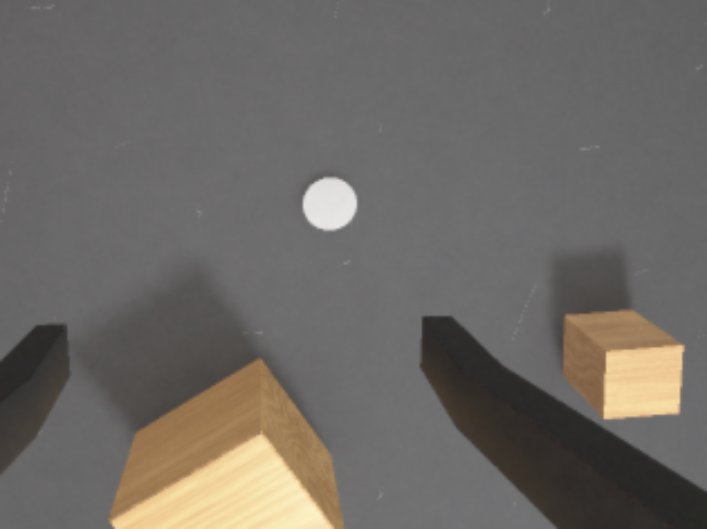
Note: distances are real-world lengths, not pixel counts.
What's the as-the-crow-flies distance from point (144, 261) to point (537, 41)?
roughly 18.7 cm
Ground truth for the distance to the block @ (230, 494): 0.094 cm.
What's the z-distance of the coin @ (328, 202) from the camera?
roughly 23.3 cm
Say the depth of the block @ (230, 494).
0.094 cm can't be right. It looks like about 22 cm.
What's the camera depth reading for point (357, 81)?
roughly 21.8 cm
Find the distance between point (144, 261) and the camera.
roughly 23.1 cm
